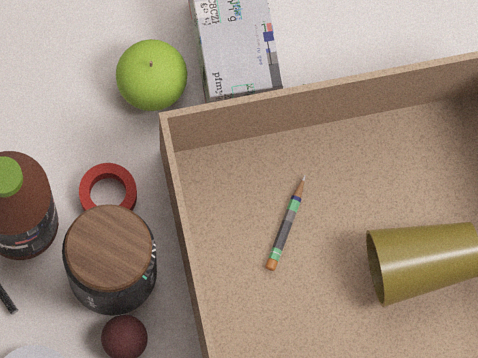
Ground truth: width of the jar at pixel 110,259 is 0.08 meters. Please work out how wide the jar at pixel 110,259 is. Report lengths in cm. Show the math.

Real size = 8.0 cm (given)
Answer: 8.0 cm
